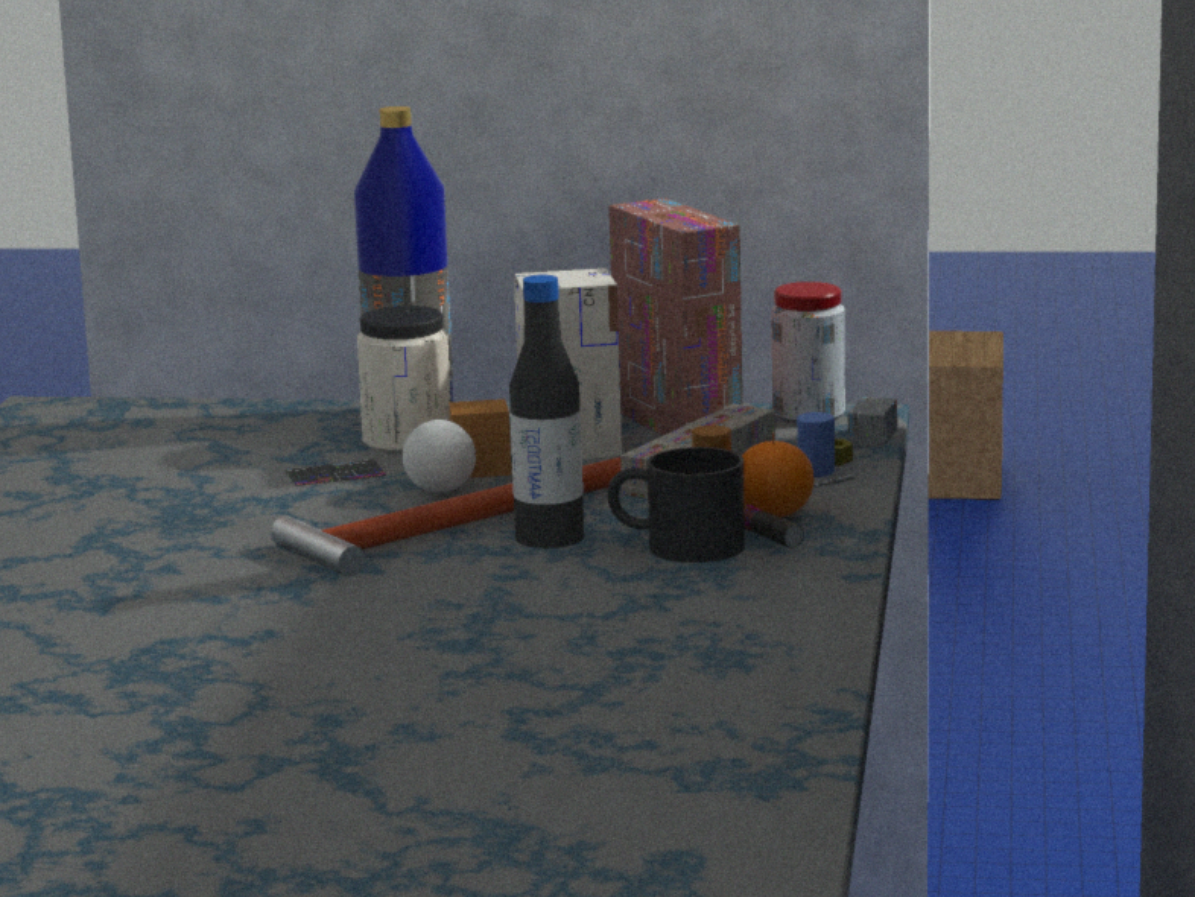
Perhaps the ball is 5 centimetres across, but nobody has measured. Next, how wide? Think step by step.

Depth ≈ 265.3 cm
Edge pixels: (403, 456), (475, 456)
Apparent size = 475 - 403 = 72 px
Focal length ≈ 2930 px
Real size = depth × apparent size / focal length = 265.3 × 72 / 2930 = 6.5 cm
